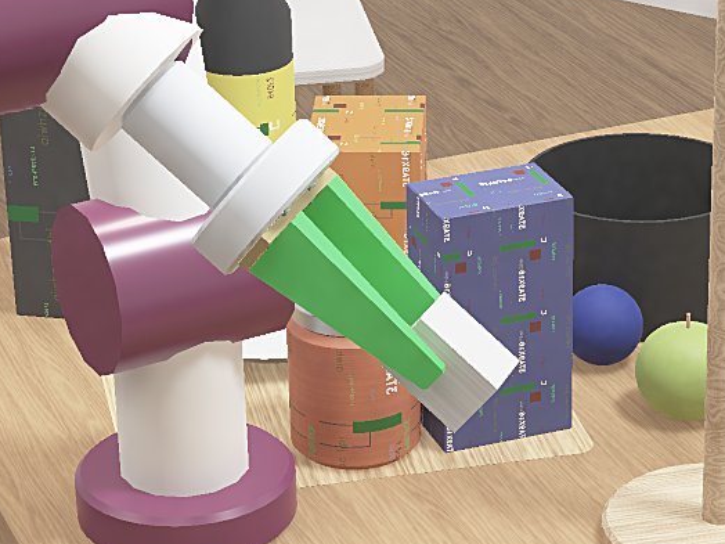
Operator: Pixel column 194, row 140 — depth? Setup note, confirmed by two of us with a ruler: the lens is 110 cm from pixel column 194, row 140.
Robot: 110 cm
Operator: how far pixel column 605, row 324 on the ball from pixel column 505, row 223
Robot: 14 cm
